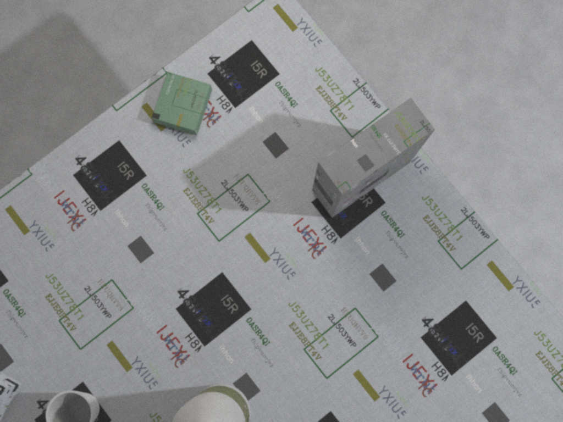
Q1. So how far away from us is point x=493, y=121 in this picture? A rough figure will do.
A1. 190 centimetres or so.

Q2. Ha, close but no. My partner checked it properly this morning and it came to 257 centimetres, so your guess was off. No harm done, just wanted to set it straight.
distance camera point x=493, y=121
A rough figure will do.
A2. Depth: 257 centimetres.

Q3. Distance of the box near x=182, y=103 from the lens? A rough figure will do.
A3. 166 centimetres.

